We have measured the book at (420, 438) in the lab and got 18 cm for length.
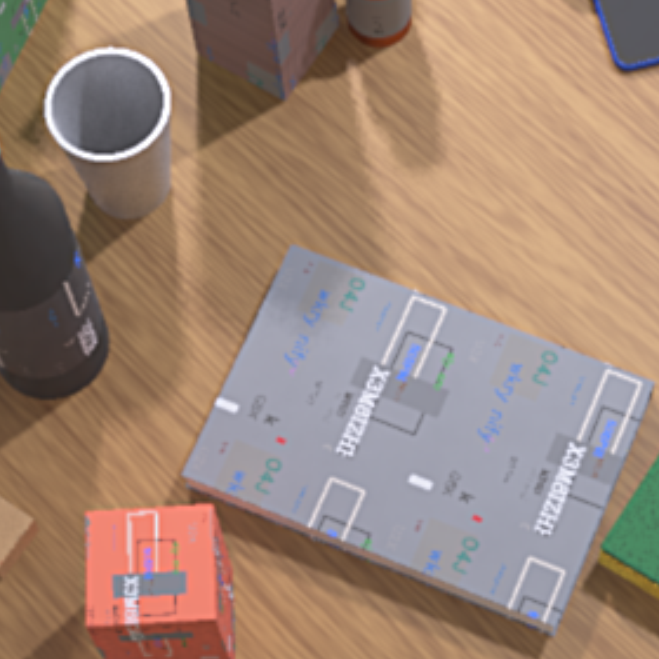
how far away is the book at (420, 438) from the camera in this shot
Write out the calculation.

Real size ~ 18.0 cm, as given
Edge pixels: (236, 360), (604, 509)
Apparent size = sqrt((604 - 236)**2 + (509 - 360)**2) = 397 px
Focal length ~ 2420 px
Distance from the camera = focal length * real size / apparent size = 2420 * 18.0 / 397 = 109.7 cm
